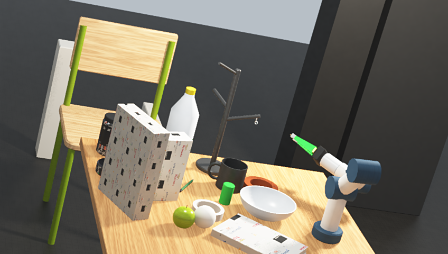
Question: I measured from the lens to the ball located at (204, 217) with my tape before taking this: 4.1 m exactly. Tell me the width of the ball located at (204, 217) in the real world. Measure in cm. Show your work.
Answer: Distance from the camera ≈ 410.0 cm (as stated)
Edges: (195, 216), (215, 216)
Apparent size = 215 - 195 = 20 px
Focal length ≈ 1130 px
True size = distance from the camera · apparent size / focal length = 410.0 · 20 / 1130 = 7.3 cm
